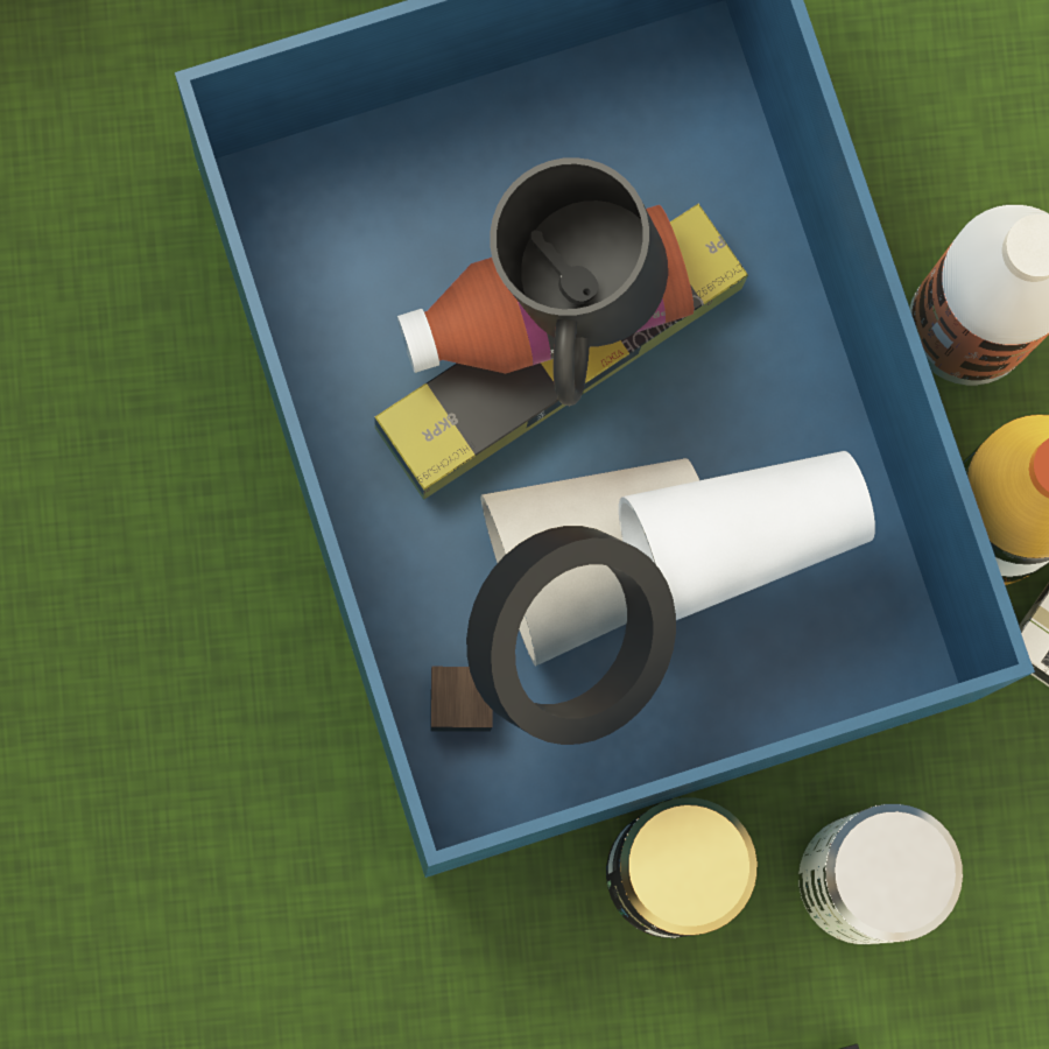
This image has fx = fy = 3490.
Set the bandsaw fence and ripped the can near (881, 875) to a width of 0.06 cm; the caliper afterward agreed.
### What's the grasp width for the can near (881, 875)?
About 0.06m, going by the photo. Is 0.06 cm a typo?

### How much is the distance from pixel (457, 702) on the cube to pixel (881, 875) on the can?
0.24m

